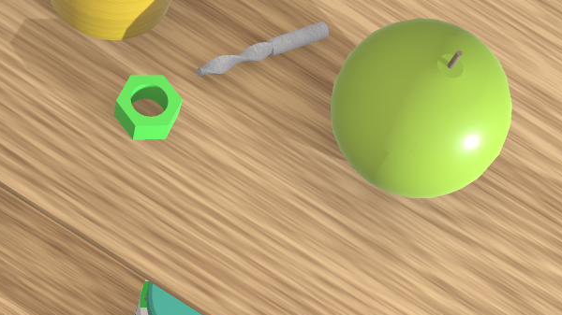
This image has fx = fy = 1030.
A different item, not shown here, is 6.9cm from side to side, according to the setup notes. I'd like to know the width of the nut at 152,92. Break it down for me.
Distance ≈ 45.6 cm
Opposite edges: (121, 93), (174, 121)
Size in pixels = √((174 - 121)² + (121 - 93)²) = 60 px
Real size = distance × size in pixels / focal length = 45.6 × 60 / 1030 = 2.7 cm
